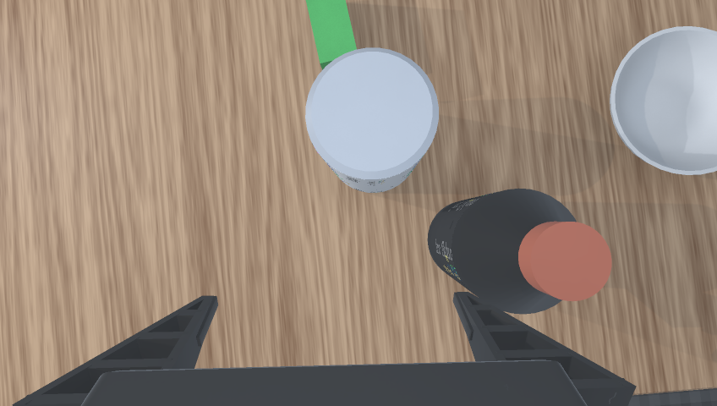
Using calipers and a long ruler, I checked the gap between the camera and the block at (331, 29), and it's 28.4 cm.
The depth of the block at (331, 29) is 28.4 cm.
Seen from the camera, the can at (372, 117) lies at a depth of 21.3 cm.
